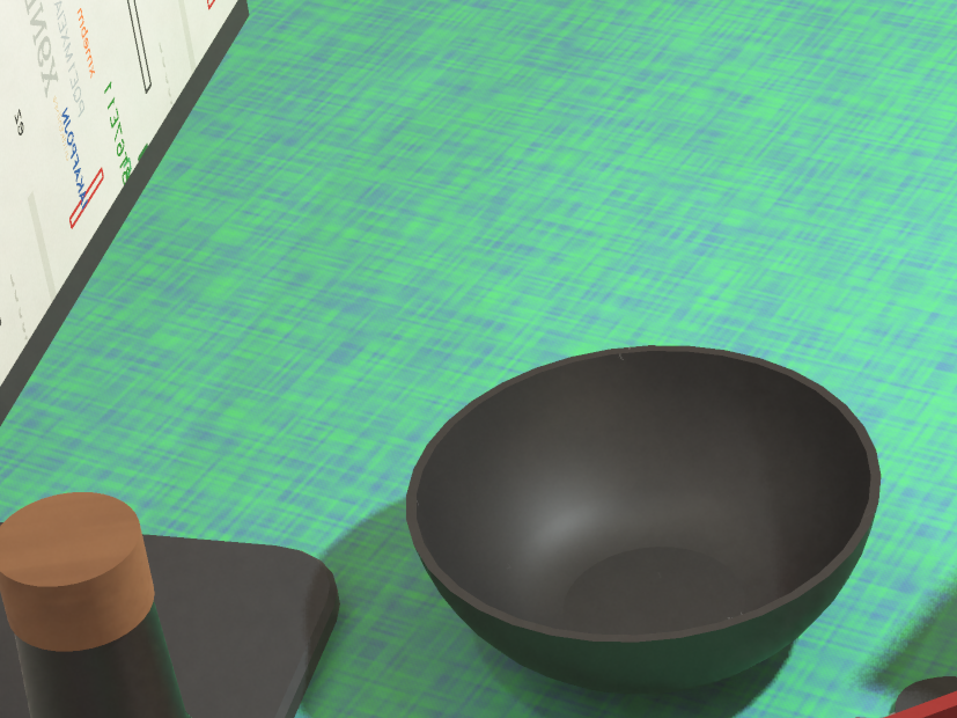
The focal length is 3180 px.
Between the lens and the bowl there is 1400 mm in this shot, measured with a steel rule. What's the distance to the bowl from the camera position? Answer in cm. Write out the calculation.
Distance from the camera = 140.0 cm (your figure)
No estimate is needed, so the answer is 140.0 cm.
